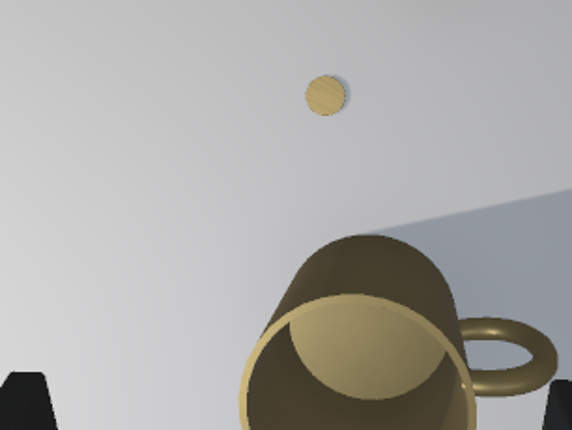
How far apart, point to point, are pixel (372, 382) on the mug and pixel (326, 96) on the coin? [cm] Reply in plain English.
Estimated: 14.5 cm.

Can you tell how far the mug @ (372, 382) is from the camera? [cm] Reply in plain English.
34.3 cm.

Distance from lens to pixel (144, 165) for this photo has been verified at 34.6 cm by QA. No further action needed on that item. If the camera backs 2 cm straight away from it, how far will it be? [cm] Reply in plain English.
It works out to 36.6 cm.

